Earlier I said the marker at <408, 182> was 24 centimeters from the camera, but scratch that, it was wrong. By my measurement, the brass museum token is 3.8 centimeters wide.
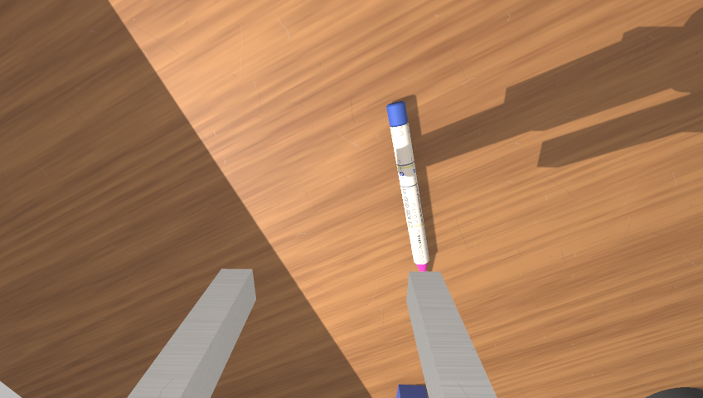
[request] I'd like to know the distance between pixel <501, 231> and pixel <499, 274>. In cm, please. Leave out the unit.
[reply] 4
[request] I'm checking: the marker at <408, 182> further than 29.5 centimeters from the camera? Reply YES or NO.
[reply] NO.
